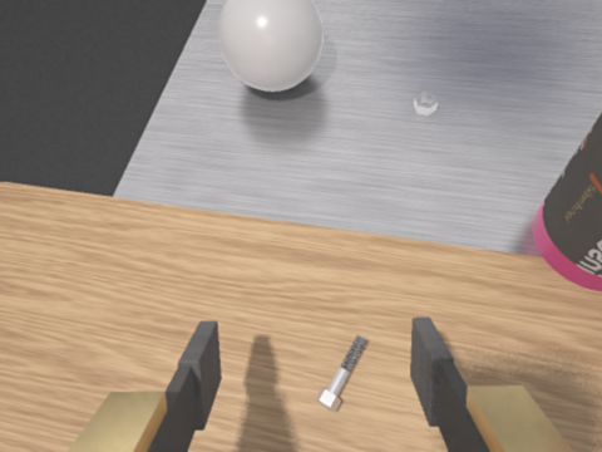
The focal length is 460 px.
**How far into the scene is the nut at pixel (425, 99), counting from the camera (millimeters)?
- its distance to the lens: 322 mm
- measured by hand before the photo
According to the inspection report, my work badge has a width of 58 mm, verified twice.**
322 mm

